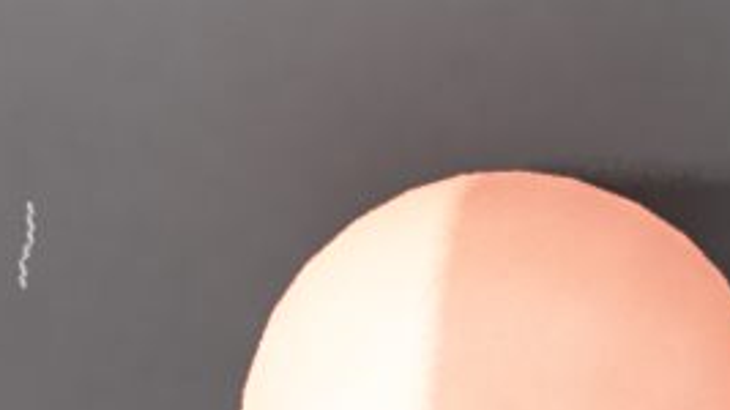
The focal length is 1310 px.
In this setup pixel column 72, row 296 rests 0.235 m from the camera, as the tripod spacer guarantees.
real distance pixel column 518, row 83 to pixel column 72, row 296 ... 0.086 m
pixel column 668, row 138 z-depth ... 0.221 m
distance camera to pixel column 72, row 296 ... 0.235 m
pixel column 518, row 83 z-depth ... 0.219 m
